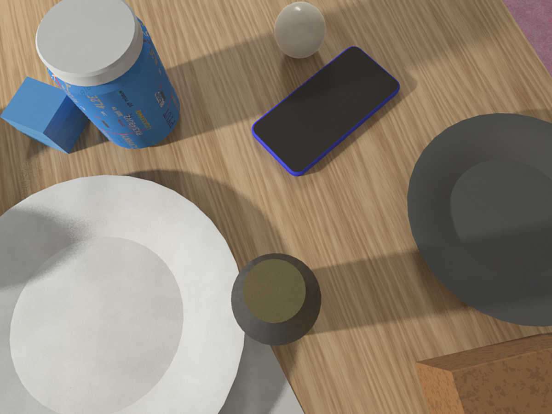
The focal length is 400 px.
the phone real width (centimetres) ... 7.3
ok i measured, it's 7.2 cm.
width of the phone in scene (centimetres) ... 7.2
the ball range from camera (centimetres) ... 38.1
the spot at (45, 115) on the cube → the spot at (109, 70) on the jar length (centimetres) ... 11.6
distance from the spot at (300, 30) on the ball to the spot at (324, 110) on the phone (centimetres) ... 7.9
